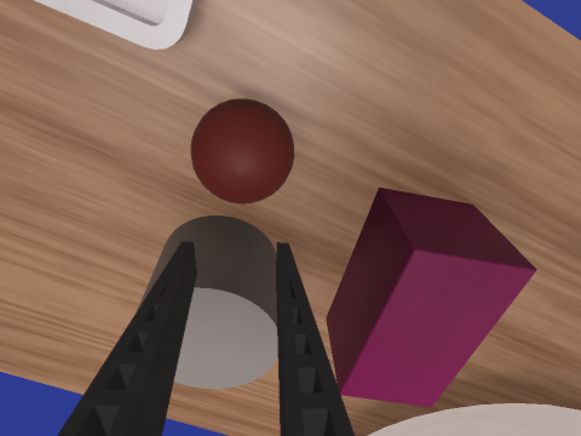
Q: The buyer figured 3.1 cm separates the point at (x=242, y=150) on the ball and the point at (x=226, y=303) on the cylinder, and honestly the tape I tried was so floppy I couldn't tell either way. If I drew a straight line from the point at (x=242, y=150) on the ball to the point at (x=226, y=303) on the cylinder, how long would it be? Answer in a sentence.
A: The distance is about 5.8 cm.
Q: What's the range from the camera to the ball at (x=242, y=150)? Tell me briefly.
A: 11.9 cm or so.
